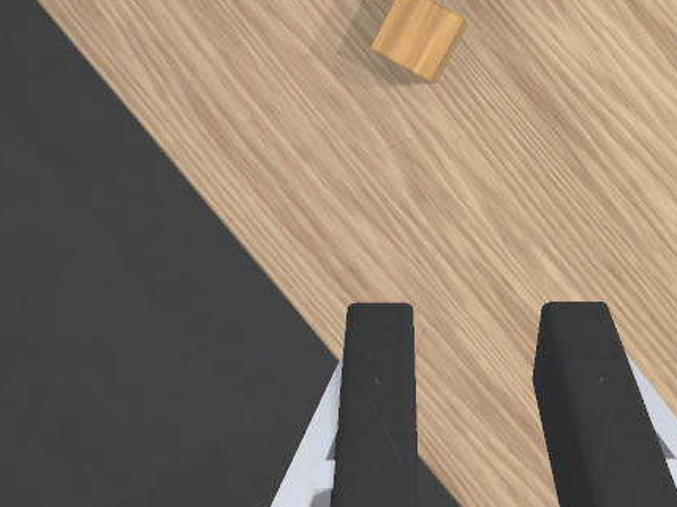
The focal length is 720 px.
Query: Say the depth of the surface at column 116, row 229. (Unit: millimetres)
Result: Depth: 1390 mm.
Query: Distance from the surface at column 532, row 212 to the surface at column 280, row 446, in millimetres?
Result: Straight line: 1127 mm.
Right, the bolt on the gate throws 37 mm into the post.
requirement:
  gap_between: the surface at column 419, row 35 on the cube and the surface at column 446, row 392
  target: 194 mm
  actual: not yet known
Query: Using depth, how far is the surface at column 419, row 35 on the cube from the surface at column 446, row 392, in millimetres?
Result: ~192 mm
